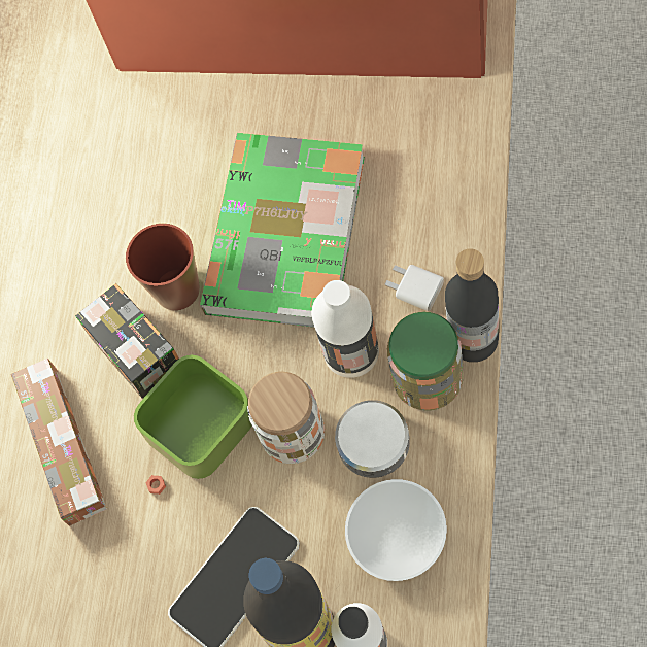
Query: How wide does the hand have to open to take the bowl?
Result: approx. 0.11 m
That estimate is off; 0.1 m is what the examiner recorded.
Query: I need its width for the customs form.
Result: 0.1 m
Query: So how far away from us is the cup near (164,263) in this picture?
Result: approx. 1.62 m
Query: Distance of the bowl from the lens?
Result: approx. 1.49 m
